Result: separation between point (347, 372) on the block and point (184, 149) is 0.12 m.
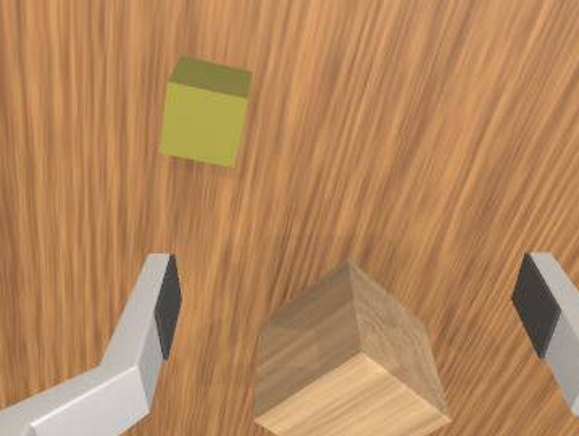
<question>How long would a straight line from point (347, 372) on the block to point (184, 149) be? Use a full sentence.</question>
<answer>The distance from point (347, 372) on the block to point (184, 149) is 0.12 m.</answer>
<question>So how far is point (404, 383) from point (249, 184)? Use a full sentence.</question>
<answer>A string stretched from point (404, 383) to point (249, 184) would measure 0.118 m.</answer>
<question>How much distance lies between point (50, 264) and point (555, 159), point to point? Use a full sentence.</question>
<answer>The straight-line distance between point (50, 264) and point (555, 159) is 0.263 m.</answer>
